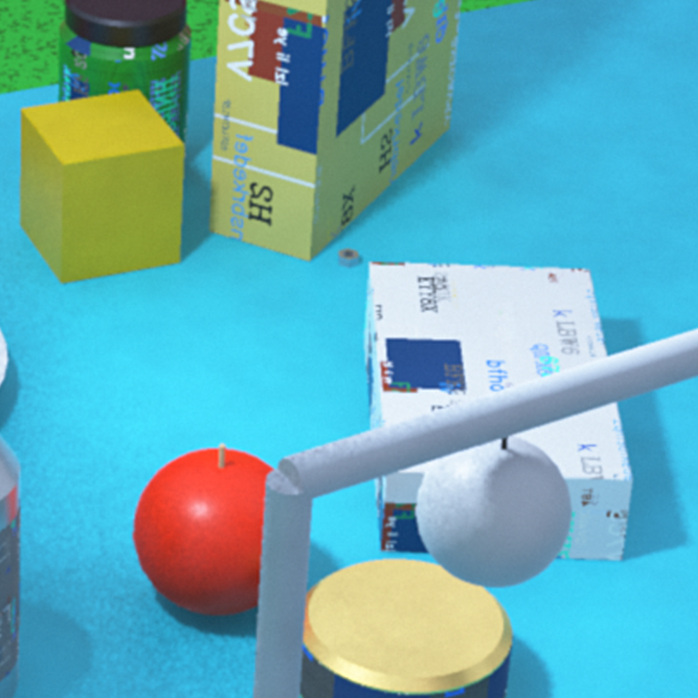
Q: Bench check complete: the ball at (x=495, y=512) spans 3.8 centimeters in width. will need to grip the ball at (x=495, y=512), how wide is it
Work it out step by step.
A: Physical span = 3.8 cm (as stated)
Answer: 3.8 cm
